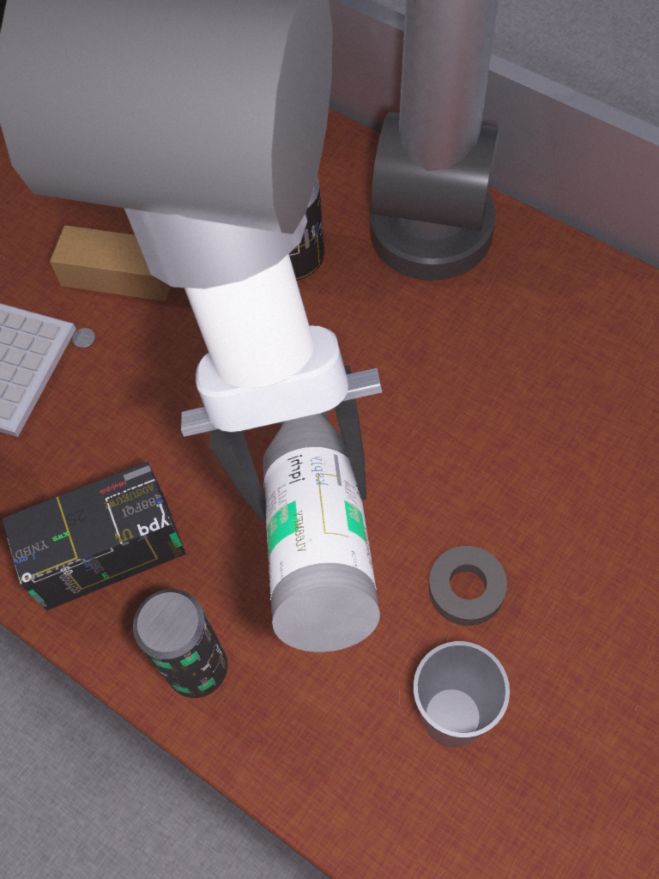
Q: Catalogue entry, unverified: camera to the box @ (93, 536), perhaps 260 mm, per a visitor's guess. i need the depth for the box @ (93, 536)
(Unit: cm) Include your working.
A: Real span ≈ 13.3 cm
Edges: (16, 567), (168, 508)
Span in pixels = sqrt((168 - 16)^2 + (567 - 508)^2) = 163 px
Focal length ≈ 990 px
Depth = focal length * real span / span in pixels = 990 * 13.3 / 163 = 80.8 cm
